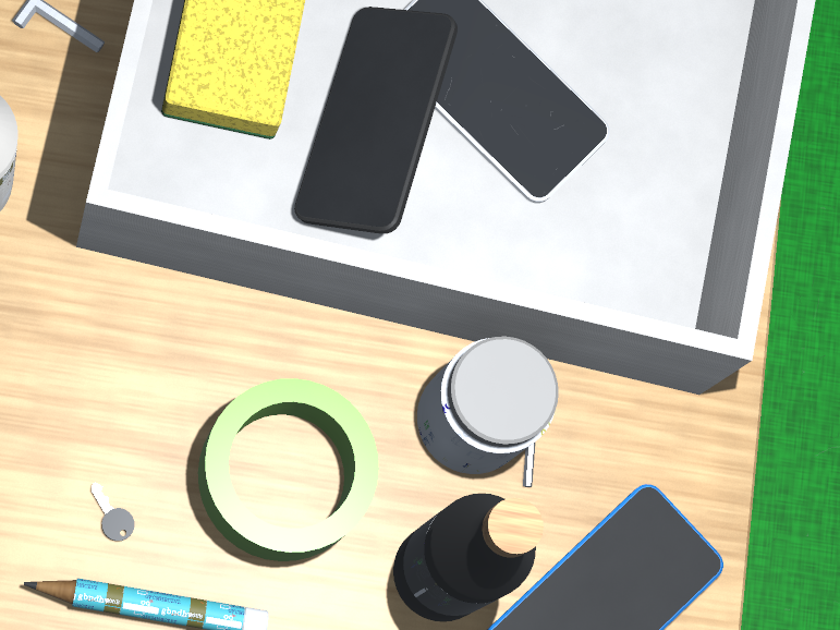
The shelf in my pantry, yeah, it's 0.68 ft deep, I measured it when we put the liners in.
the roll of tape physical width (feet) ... 0.4
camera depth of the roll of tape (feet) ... 5.7
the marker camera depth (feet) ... 5.6
